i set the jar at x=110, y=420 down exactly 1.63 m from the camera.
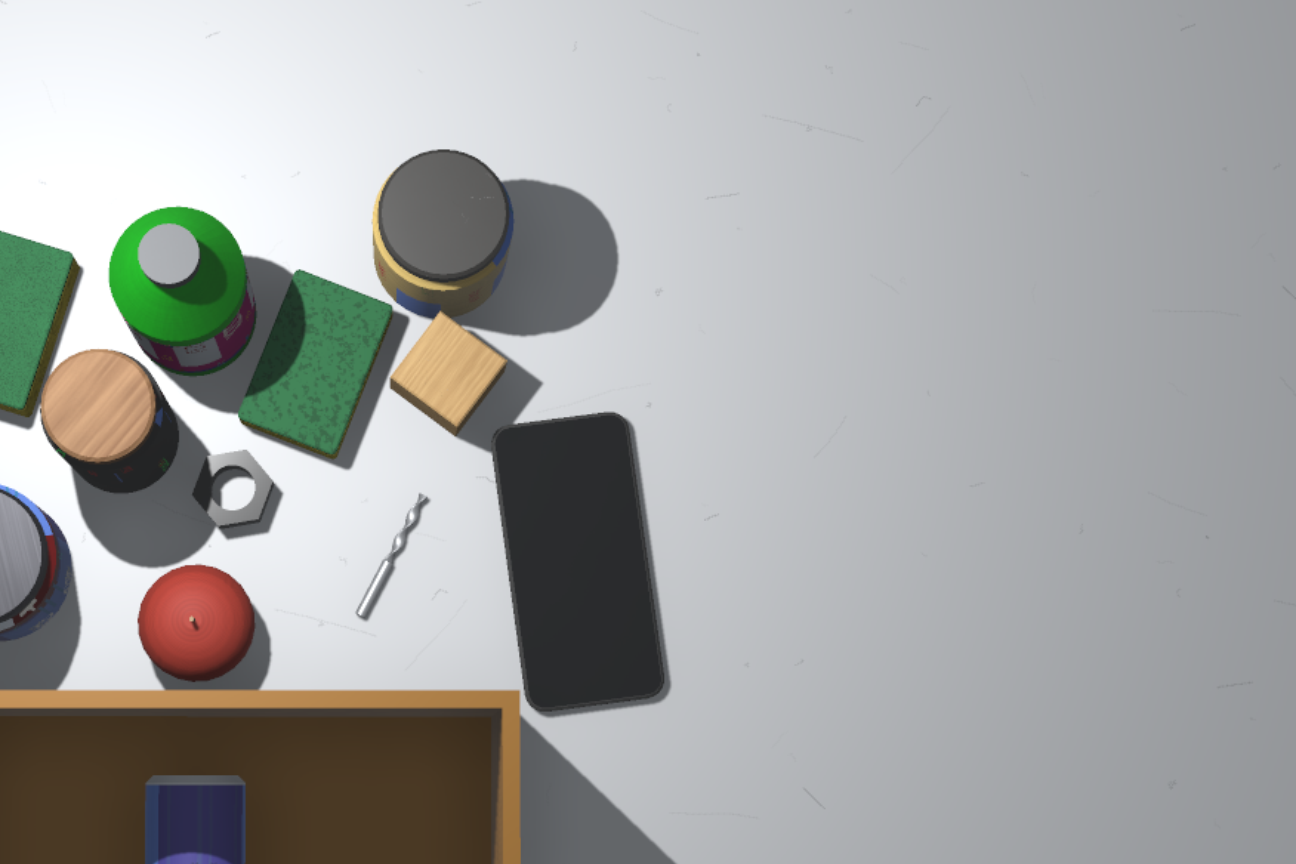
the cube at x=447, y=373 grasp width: 0.05 m
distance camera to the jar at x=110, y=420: 1.63 m
